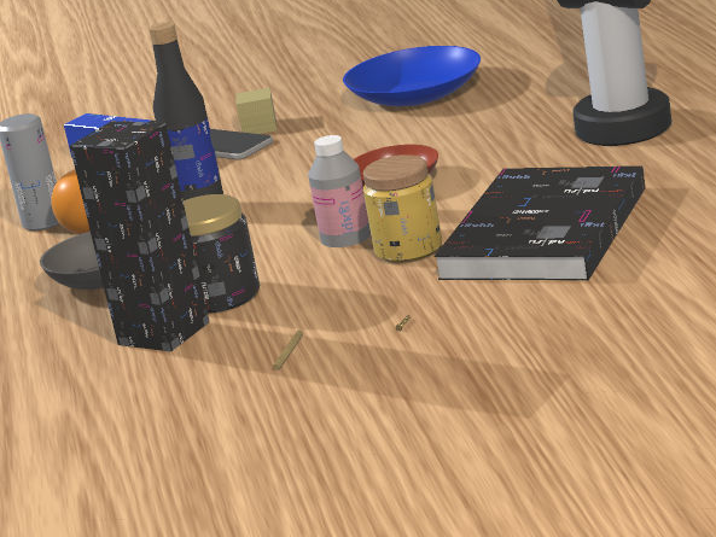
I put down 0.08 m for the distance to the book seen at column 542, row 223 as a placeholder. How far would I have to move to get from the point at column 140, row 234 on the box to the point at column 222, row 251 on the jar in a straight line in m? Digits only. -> 0.12
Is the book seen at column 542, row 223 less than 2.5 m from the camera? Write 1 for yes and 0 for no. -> 1
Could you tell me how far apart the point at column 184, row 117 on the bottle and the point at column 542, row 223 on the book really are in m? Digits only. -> 0.46
